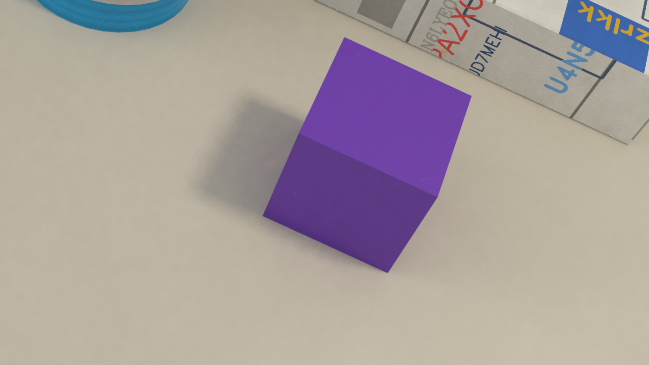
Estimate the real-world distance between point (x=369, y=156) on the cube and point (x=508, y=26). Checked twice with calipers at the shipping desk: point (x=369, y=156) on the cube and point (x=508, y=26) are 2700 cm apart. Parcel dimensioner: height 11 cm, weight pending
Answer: It looks closer to 11.3 cm, so I'd double-check that 2700 cm.
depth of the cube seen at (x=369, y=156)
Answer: 34 cm
